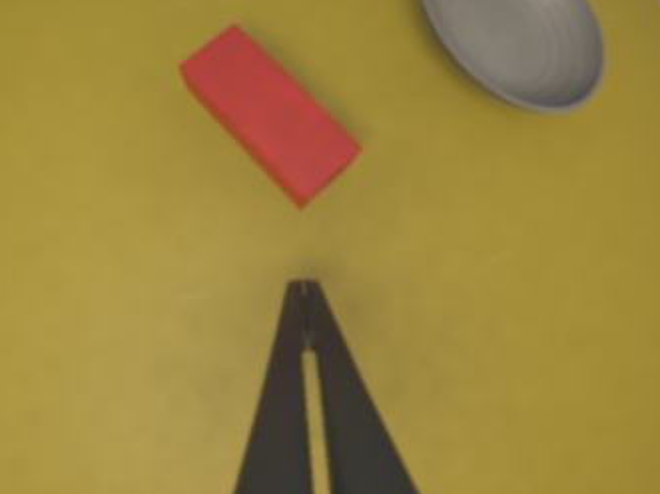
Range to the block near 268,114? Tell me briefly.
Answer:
Estimated at 174 mm.
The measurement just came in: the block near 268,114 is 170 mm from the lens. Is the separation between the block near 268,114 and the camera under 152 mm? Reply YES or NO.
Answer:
NO
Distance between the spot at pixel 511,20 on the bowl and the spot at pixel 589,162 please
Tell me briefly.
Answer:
98 mm
